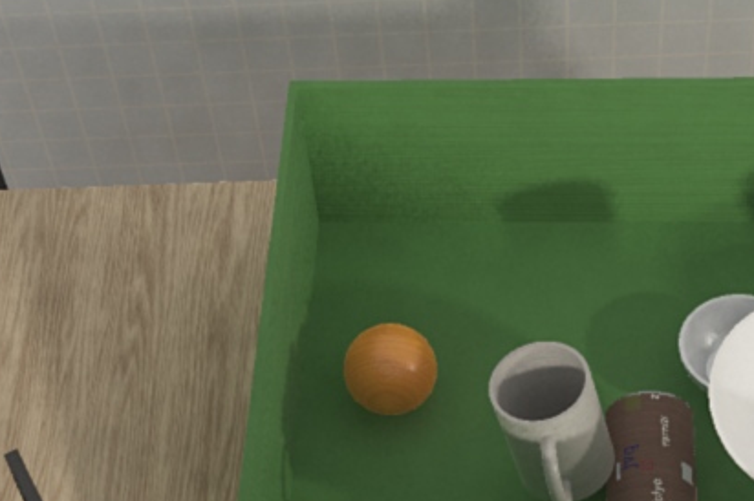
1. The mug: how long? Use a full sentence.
Along its longest axis, the mug measures 0.12 m.
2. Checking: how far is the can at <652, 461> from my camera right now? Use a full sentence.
The z-distance from the camera to the can at <652, 461> is 1.36 m.
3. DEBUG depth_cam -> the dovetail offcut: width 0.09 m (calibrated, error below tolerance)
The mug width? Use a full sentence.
For the mug, the width is 0.07 m.
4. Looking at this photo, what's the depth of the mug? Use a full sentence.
Seen from the camera, the mug lies at a depth of 1.31 m.
